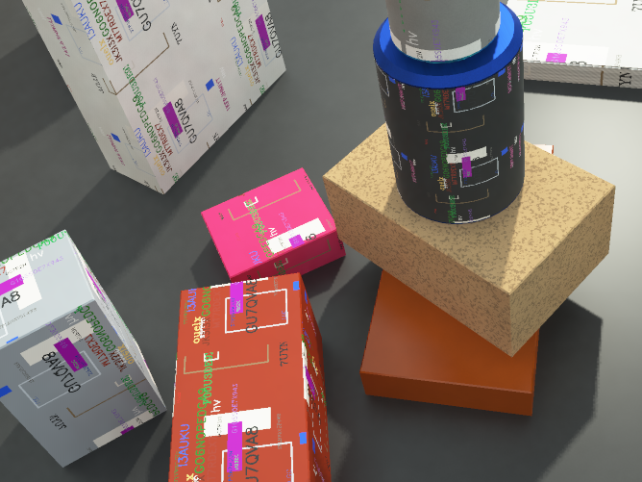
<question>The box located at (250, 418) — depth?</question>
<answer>Roughly 46 cm</answer>
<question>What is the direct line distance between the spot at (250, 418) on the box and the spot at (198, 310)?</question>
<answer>Roughly 8 cm</answer>
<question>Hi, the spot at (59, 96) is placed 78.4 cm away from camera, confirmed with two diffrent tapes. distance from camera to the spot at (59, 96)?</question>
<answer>78.4 cm</answer>
